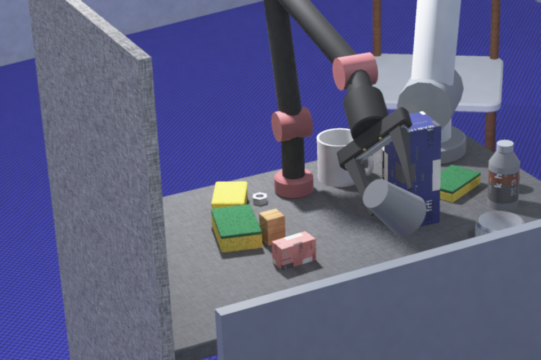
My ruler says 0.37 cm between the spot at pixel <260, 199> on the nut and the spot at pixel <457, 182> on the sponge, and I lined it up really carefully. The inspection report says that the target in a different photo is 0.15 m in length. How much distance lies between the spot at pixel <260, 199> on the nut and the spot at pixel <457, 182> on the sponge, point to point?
0.37 cm can't be right. It looks like about 0.37 m.

